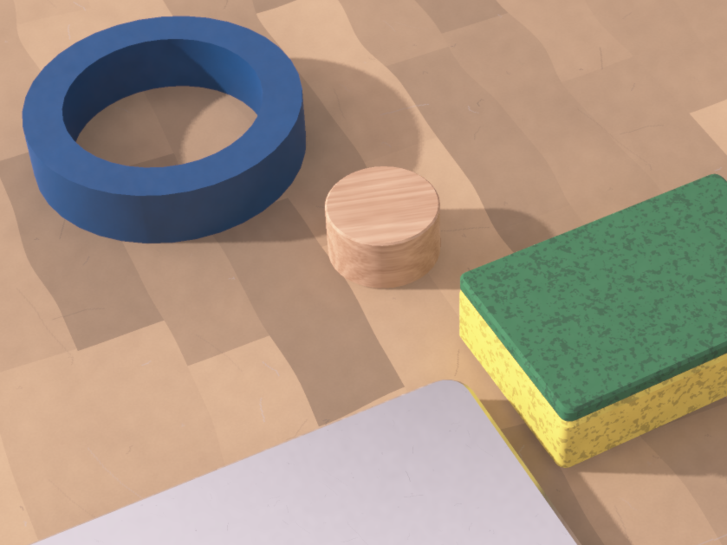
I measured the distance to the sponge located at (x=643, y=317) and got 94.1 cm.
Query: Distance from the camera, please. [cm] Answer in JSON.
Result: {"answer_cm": 94.1}
